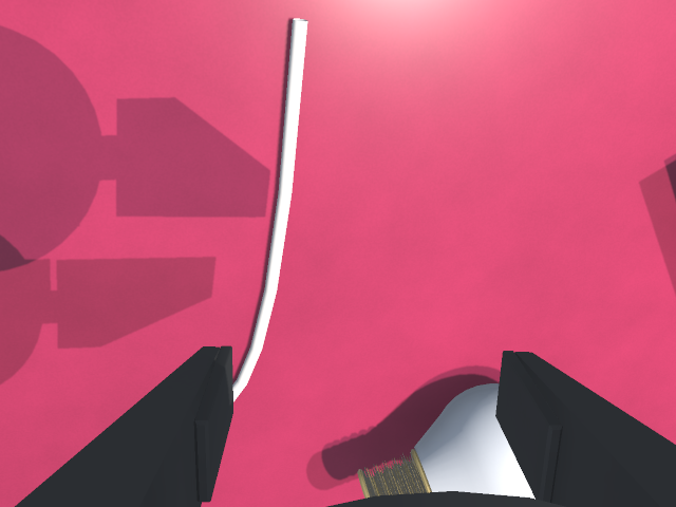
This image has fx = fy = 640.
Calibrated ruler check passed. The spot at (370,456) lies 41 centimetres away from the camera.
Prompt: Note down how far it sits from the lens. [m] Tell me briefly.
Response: From what you told me, 0.41 m.

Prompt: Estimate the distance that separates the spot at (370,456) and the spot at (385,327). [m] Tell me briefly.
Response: It comes to 0.101 m.

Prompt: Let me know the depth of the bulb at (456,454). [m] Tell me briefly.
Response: 0.349 m.

